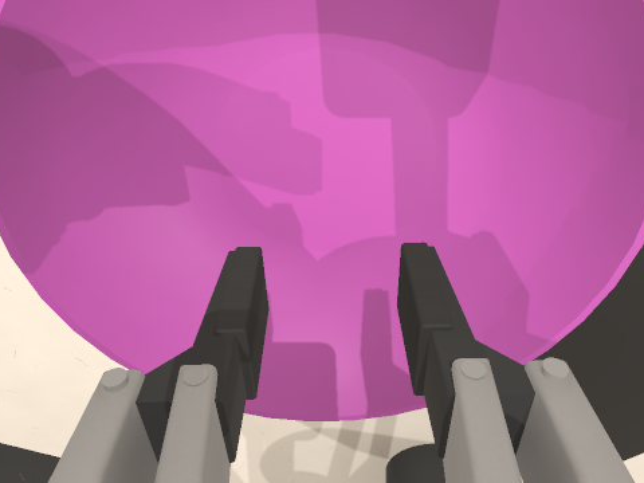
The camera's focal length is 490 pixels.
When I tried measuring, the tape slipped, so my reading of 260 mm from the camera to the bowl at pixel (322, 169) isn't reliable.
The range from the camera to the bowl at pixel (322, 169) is 169 mm.
